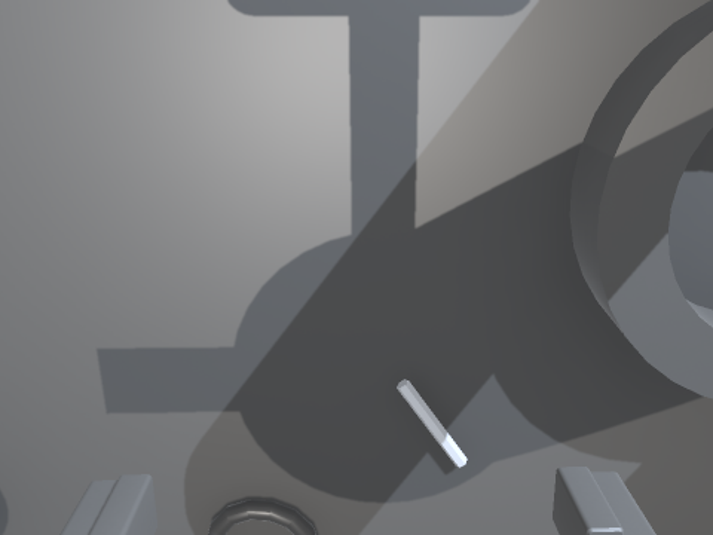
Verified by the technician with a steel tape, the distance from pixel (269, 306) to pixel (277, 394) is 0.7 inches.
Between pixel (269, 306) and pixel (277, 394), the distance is 0.7 inches.
